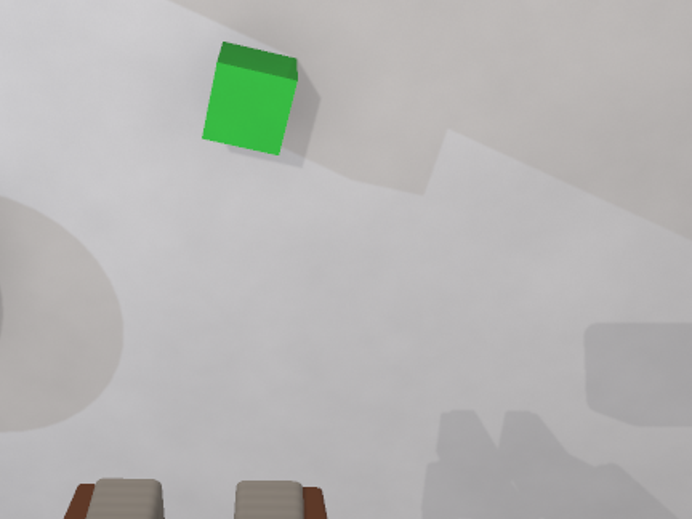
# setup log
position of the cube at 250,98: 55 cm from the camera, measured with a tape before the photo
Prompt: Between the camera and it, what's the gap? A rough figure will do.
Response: 55 cm

